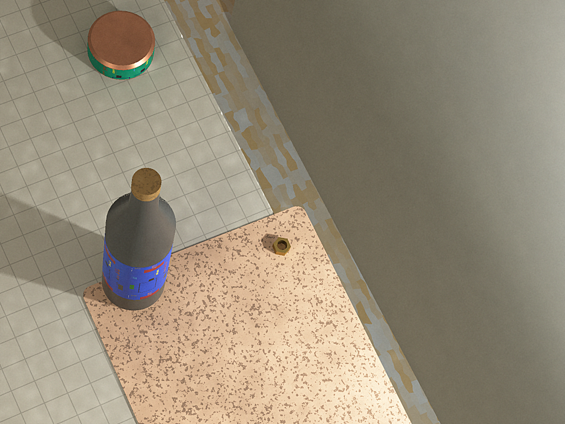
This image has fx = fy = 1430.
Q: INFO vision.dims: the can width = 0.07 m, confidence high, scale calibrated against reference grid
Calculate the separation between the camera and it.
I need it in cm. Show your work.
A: Actual size ≈ 7.0 cm, as given
Edge pixels: (88, 43), (154, 46)
Apparent size = √((154 − 88)² + (46 − 43)²) = 66 px
Distance = focal length × actual size / apparent size = 1430 × 7.0 / 66 = 151.7 cm
